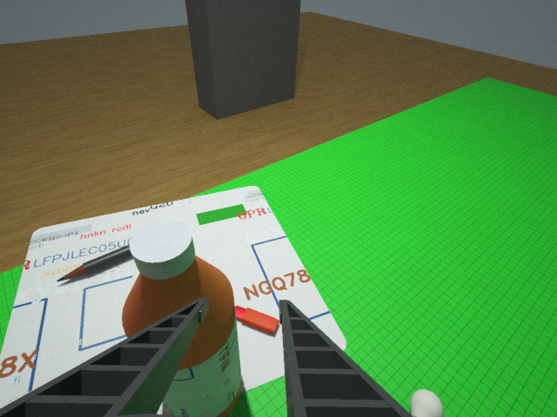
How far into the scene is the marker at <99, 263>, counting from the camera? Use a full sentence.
Seen from the camera, the marker at <99, 263> lies at a depth of 35.9 centimeters.
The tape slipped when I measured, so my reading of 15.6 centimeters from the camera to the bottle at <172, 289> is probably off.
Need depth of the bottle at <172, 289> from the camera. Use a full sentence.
The distance from the camera to the bottle at <172, 289> is 16.3 centimeters.
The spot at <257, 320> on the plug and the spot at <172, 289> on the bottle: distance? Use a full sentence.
As the crow flies, the spot at <257, 320> on the plug to the spot at <172, 289> on the bottle is 17.2 centimeters.
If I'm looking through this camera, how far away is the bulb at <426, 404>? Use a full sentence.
The bulb at <426, 404> sits 25.1 centimeters from the camera.
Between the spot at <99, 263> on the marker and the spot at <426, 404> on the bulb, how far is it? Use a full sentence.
Measured in 3D, the distance from the spot at <426, 404> on the bulb to the spot at <99, 263> on the marker is 35.2 centimeters.
